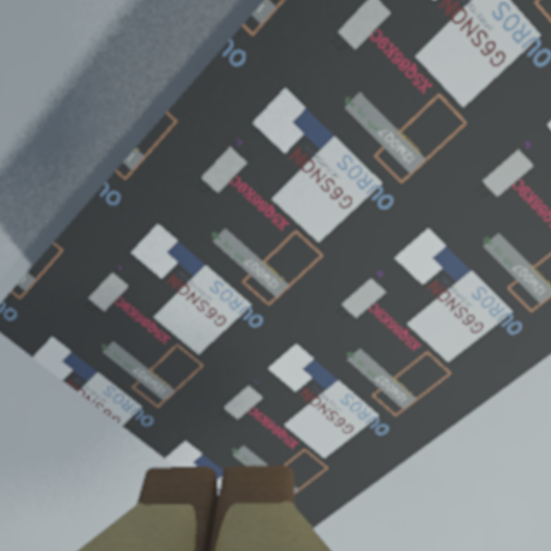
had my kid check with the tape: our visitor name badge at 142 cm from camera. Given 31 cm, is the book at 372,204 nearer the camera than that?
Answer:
yes
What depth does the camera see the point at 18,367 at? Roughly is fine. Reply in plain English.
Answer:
30 cm.
